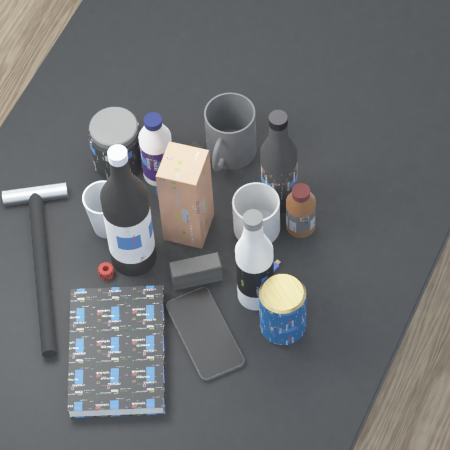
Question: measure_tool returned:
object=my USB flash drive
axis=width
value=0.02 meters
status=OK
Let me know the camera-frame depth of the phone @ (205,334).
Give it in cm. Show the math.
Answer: True size ≈ 7.6 cm
Opposite edges: (184, 344), (226, 323)
Size in the image = √((226 − 184)² + (344 − 323)²) = 47 px
Focal length ≈ 1620 px
Depth = focal length × true size / size in the image = 1620 × 7.6 / 47 = 262.0 cm
